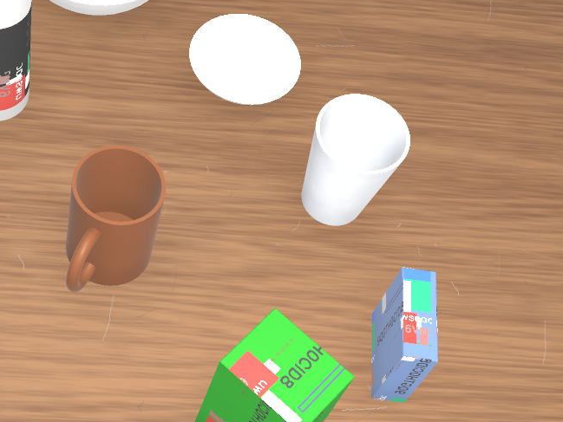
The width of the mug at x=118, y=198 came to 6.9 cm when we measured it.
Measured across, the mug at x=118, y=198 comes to 6.9 cm.
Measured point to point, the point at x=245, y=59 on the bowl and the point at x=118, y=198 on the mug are 21.1 cm apart.
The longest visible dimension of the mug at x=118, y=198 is 11.7 cm.
